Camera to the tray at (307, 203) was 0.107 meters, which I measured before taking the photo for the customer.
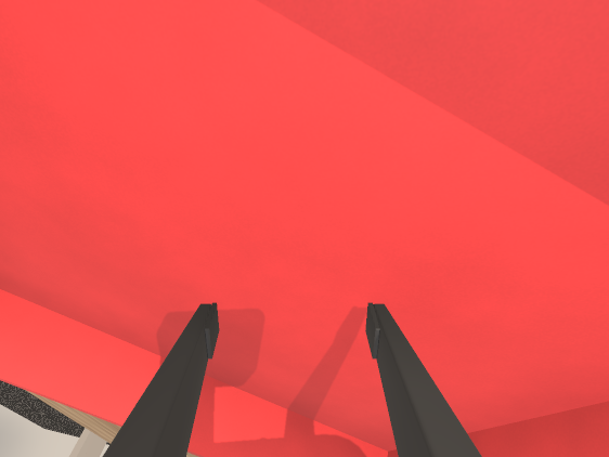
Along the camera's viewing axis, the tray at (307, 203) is 0.107 meters out.
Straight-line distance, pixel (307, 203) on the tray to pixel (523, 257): 0.055 meters.
